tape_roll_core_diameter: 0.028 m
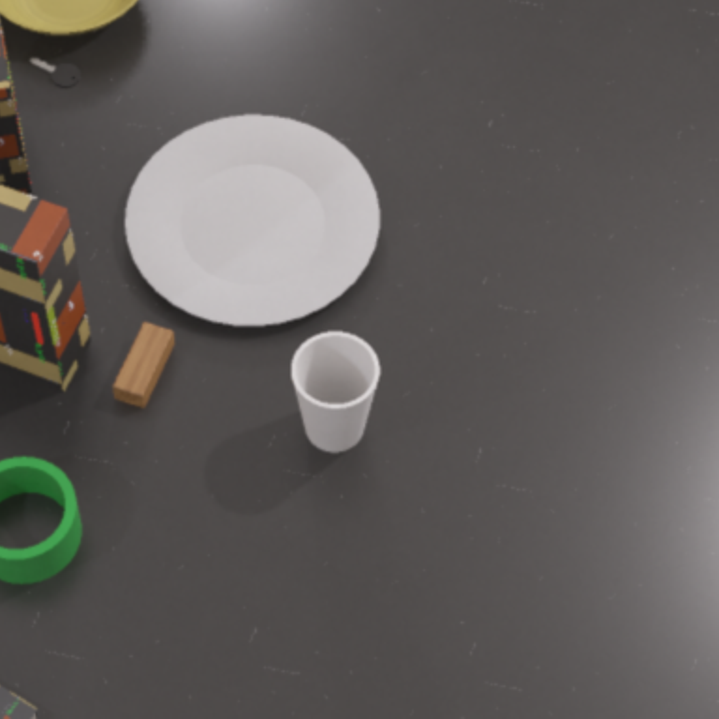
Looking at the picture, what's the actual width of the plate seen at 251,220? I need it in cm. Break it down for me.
Depth: about 189.5 cm
Opposite edges: (126, 220), (377, 220)
Span in the image = 377 - 126 = 251 px
Focal length: about 2080 px
True span = depth * span in the image / focal length = 189.5 * 251 / 2080 = 22.9 cm
